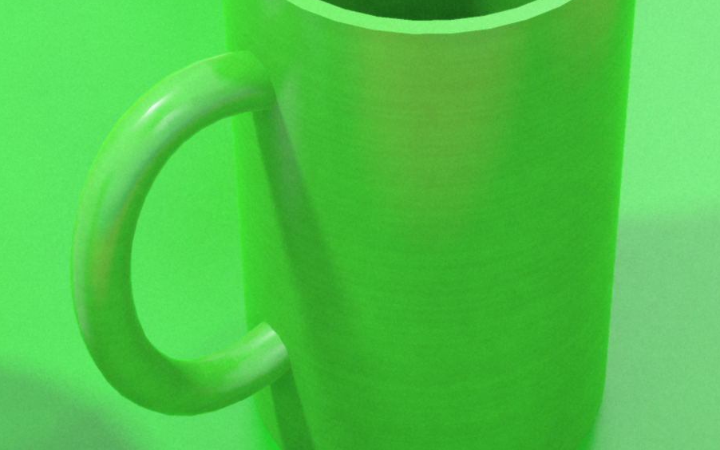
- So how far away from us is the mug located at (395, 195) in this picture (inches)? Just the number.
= 15.7
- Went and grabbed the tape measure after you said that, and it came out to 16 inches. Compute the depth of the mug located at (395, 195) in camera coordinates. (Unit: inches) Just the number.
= 16
